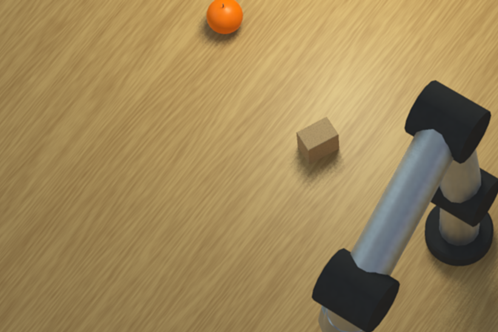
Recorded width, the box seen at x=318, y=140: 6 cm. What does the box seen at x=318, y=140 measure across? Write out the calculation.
Real span = 6.0 cm (as stated)
No estimate is needed, so the answer is 6.0 cm.
